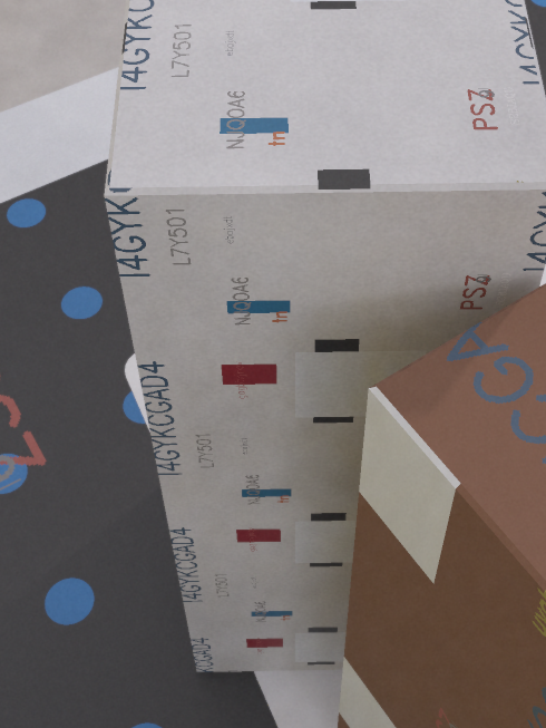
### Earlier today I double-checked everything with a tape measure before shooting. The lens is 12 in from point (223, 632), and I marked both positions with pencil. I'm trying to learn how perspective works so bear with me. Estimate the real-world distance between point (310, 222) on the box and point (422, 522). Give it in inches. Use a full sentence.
The segment joining point (310, 222) on the box and point (422, 522) has a length of 1.9 in.

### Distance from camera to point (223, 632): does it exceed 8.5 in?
Yes.

